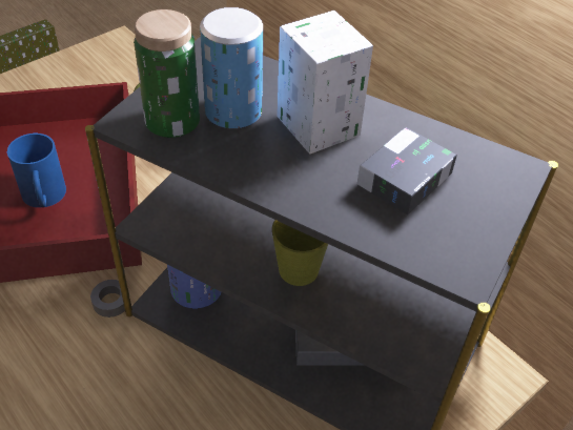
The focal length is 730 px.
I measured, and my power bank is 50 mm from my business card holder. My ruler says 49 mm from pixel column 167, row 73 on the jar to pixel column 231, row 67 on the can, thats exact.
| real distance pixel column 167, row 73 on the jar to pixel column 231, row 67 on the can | 49 mm |
